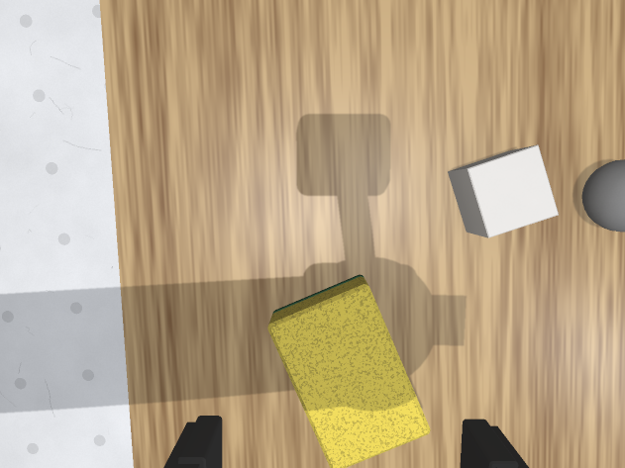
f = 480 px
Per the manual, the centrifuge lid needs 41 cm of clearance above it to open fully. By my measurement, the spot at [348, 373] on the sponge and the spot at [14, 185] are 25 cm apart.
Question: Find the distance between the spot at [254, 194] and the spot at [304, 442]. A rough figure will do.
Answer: The direct distance between the spot at [254, 194] and the spot at [304, 442] works out to 18 cm.

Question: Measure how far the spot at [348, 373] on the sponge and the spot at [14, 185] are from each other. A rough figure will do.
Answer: Going straight from the spot at [348, 373] on the sponge to the spot at [14, 185] covers 25 cm.

